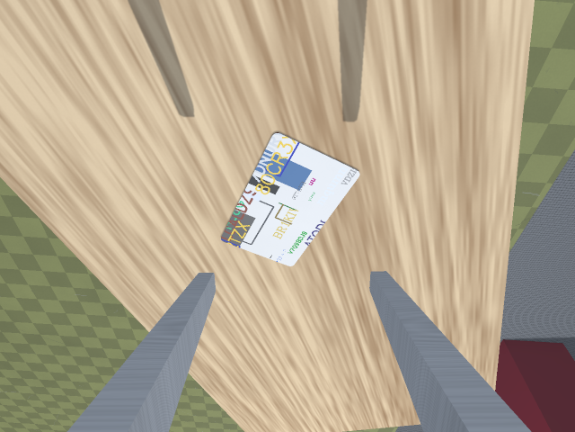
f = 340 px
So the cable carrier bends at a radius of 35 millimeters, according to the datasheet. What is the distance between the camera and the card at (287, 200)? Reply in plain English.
203 millimeters.
